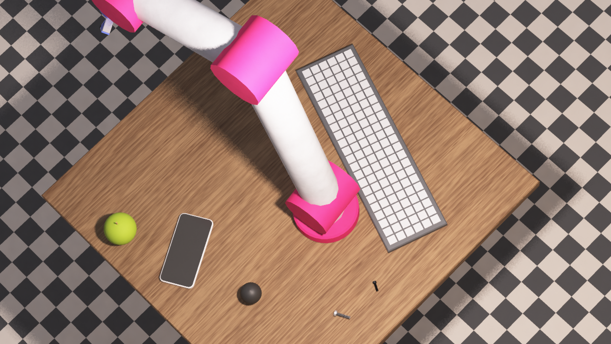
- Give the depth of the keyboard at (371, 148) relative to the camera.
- Approx. 3.38 m
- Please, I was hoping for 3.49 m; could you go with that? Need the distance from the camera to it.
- Approx. 3.38 m
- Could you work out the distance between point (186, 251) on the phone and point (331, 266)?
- Approx. 0.29 m
